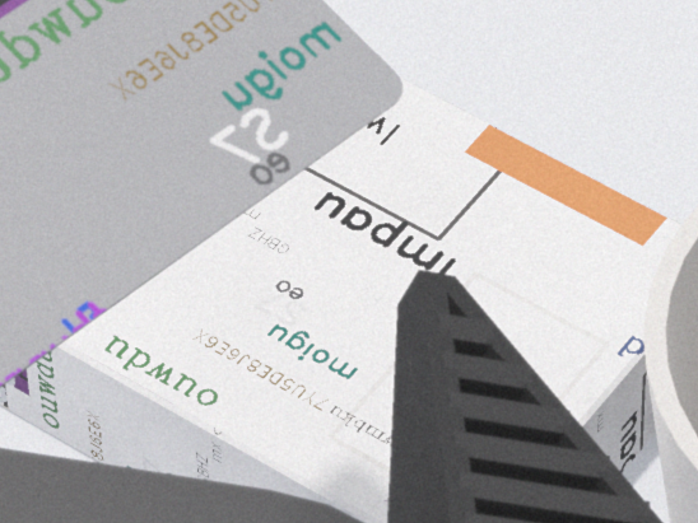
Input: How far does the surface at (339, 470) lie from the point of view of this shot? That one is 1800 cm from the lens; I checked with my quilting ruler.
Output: 1800 cm can't be right. It looks like about 79 cm.
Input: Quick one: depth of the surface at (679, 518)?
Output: roughly 71.9 cm
